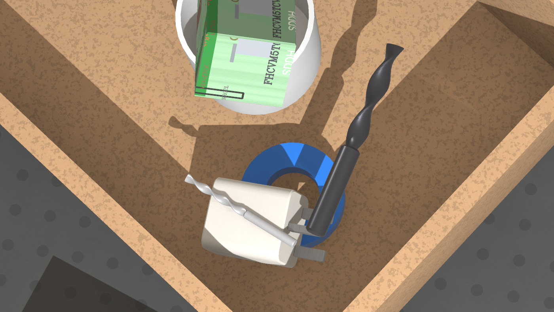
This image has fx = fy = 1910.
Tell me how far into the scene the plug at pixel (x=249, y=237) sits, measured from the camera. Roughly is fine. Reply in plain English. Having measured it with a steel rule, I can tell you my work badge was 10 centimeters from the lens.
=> The z-distance from the camera to the plug at pixel (x=249, y=237) is 106 centimeters.
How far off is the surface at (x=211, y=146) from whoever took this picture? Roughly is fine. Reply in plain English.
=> The surface at (x=211, y=146) is at a depth of 113 centimeters.
